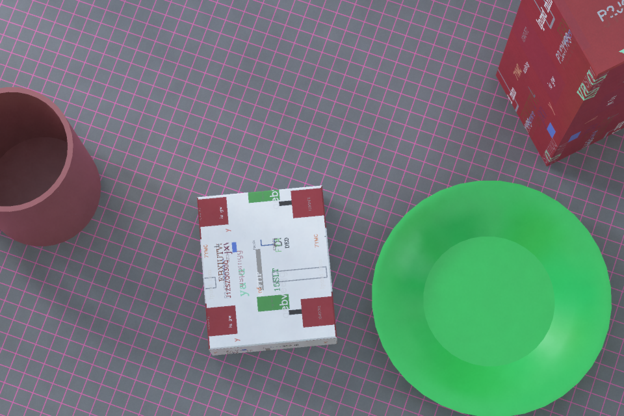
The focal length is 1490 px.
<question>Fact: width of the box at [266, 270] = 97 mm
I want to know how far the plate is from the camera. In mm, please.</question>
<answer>1175 mm from the camera.</answer>
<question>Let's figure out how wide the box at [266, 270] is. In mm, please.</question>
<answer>You said it's 97 mm.</answer>
